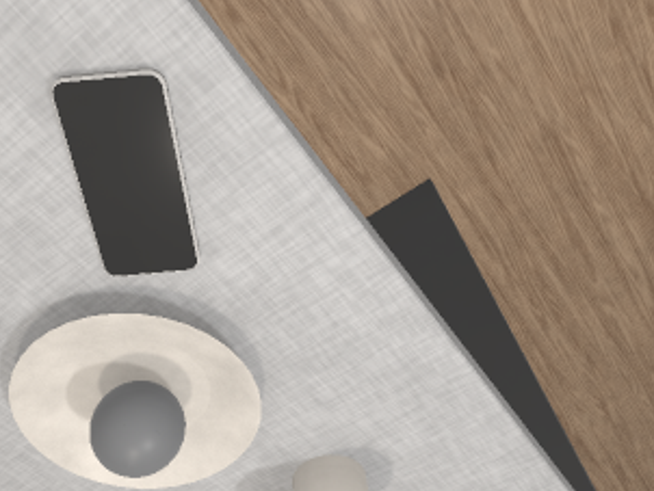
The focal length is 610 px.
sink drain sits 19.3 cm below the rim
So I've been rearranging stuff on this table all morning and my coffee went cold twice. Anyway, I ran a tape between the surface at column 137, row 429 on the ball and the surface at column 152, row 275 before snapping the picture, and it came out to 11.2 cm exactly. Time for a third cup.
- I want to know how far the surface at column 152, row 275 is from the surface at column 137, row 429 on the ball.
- Straight line: 11.2 cm.
